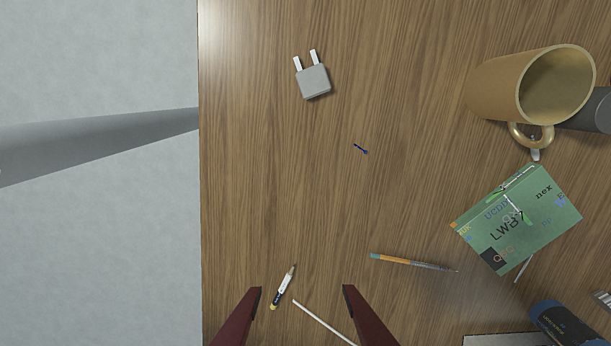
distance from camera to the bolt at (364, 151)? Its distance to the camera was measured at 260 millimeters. 260 millimeters
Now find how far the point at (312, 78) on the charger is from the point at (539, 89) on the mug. 203 millimeters
